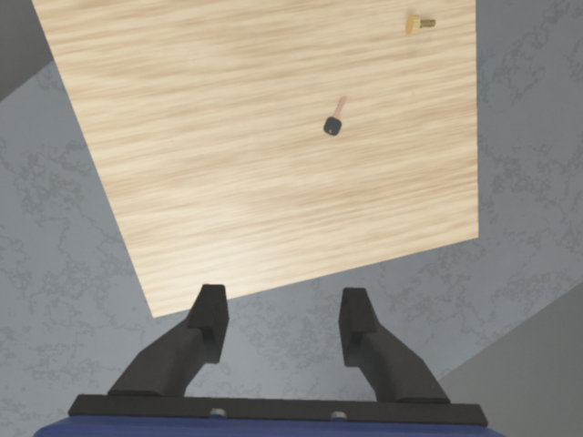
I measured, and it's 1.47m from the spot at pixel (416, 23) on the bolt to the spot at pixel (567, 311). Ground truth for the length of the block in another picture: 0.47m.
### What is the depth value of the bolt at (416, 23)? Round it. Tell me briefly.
Measured from the camera, the bolt at (416, 23) is 0.3m away.

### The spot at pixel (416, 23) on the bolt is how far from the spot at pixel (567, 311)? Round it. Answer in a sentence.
As the crow flies, the spot at pixel (416, 23) on the bolt to the spot at pixel (567, 311) is 1.47m.

